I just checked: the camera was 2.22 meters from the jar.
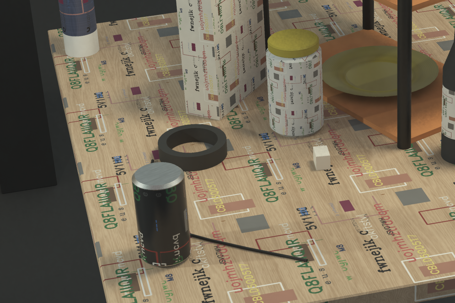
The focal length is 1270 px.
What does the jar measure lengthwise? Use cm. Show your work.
Depth ≈ 222.0 cm (given)
Endpoints: (292, 28), (296, 137)
Apparent size = √((296 − 292)² + (137 − 28)²) = 109 px
Physical size = depth × apparent size ÷ focal length = 222.0 × 109 ÷ 1270 = 19.1 cm
